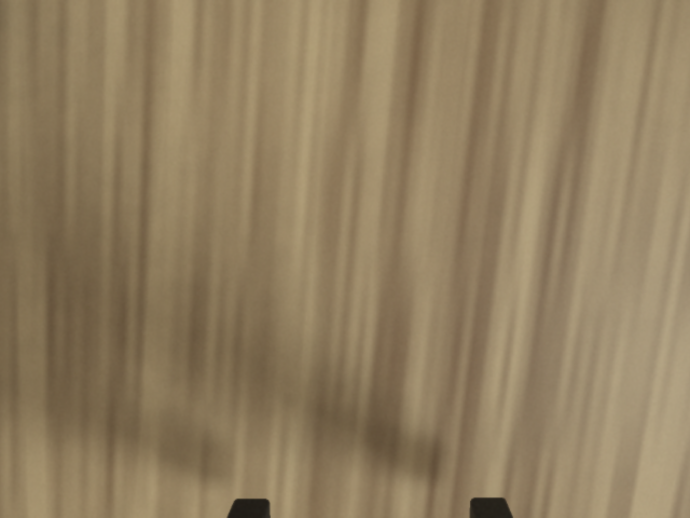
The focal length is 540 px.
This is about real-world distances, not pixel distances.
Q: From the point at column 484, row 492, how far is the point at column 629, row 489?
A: about 33 mm
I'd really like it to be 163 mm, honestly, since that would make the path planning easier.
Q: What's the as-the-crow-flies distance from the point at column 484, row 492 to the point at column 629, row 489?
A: about 33 mm
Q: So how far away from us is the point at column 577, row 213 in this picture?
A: about 112 mm
